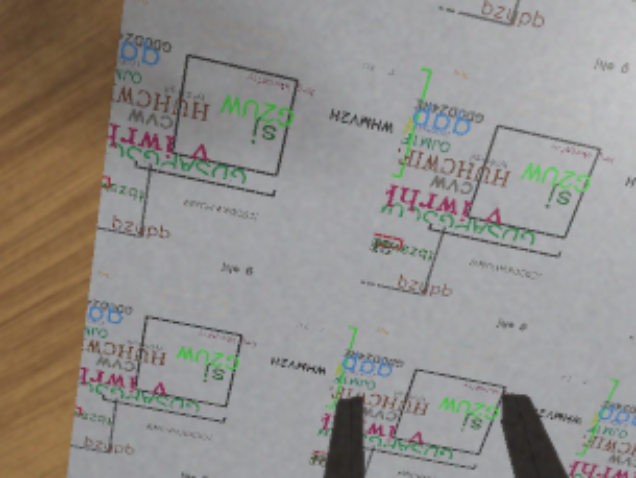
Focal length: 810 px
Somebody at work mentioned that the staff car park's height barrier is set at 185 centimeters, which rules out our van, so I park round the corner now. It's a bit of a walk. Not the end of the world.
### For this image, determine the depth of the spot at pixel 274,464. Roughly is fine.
Roughly 21 centimeters from the viewpoint.

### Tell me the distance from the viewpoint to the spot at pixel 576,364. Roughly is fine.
The camera is 19 centimeters from the spot at pixel 576,364.

